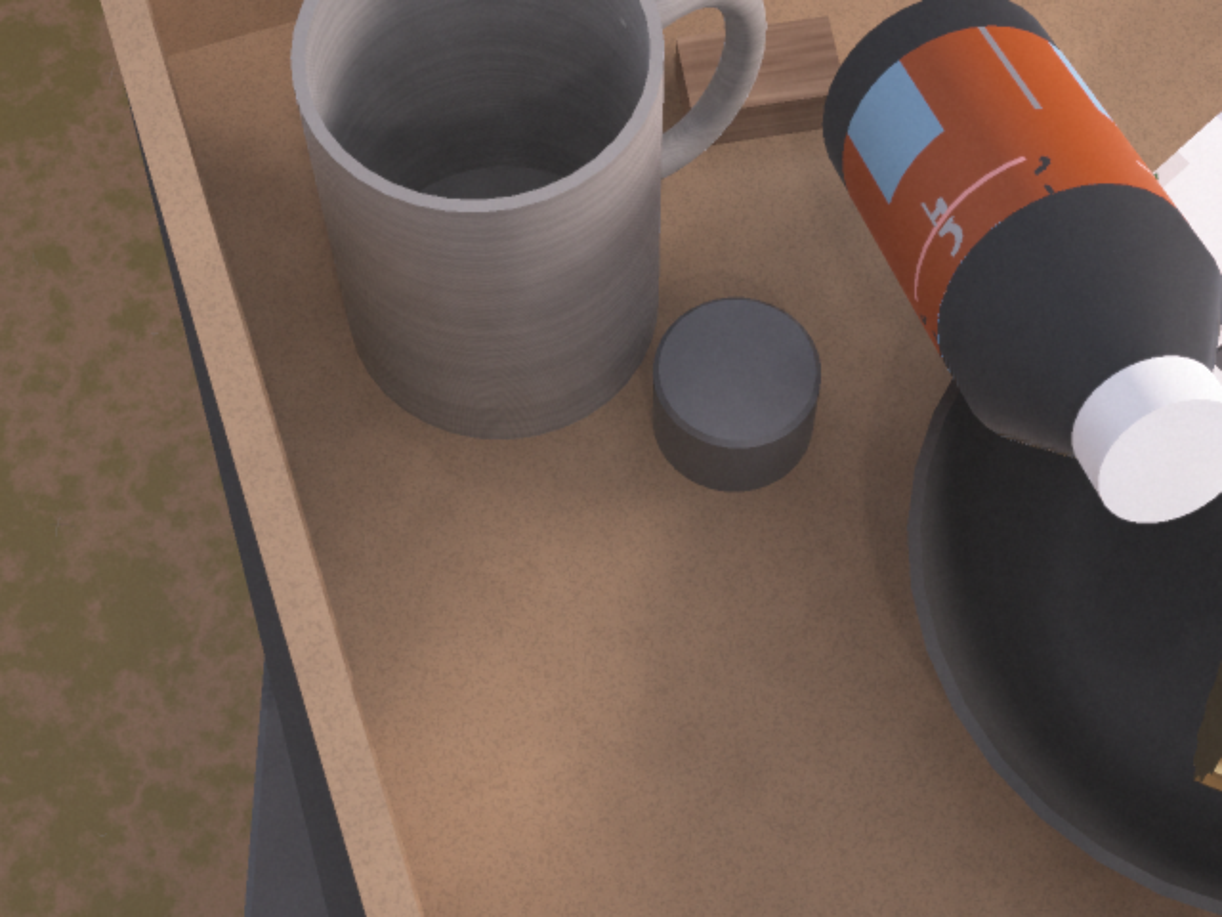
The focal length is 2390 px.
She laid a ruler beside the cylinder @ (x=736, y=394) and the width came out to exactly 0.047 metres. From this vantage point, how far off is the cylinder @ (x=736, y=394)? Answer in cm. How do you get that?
True span: about 4.7 cm (from the question)
Edge pixels: (653, 395), (818, 395)
Span in pixels = 818 - 653 = 165 px
Distance from the camera = focal length * true span / span in pixels = 2390 * 4.7 / 165 = 68.1 cm
